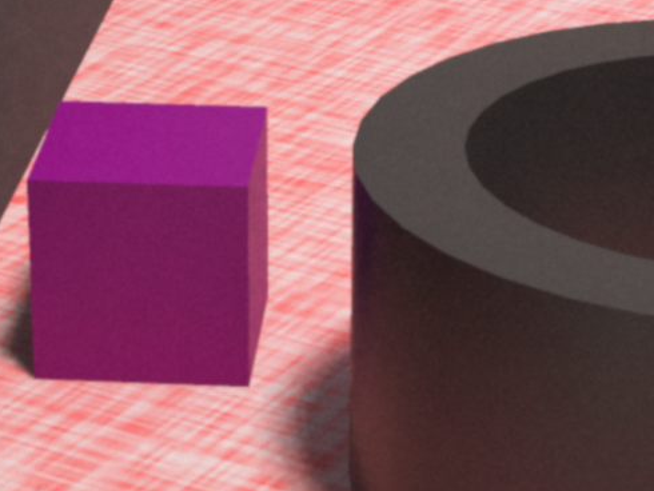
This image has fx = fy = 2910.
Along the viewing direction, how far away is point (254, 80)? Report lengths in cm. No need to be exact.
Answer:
53 cm.
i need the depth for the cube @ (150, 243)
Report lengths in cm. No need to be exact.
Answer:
41 cm.
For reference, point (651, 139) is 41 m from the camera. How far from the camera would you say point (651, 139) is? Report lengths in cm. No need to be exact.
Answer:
It looks closer to 41 cm, so I'd double-check that 41 m.
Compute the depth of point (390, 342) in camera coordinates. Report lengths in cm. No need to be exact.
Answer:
36 cm.
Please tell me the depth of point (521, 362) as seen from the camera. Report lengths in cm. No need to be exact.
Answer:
34 cm.
